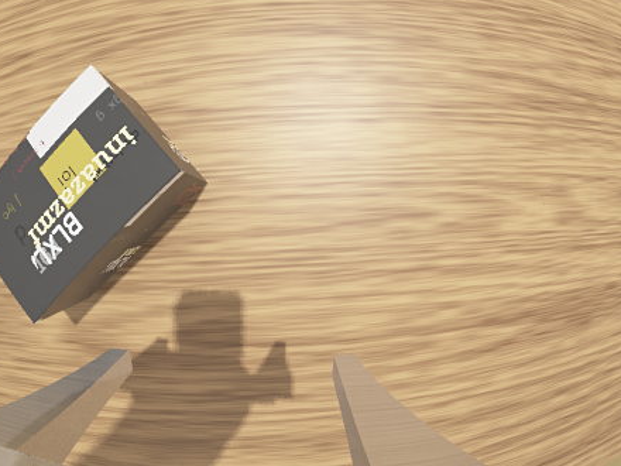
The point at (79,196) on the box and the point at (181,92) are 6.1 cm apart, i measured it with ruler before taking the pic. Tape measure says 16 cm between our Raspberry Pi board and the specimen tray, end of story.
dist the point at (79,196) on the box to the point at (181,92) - 6.1 cm
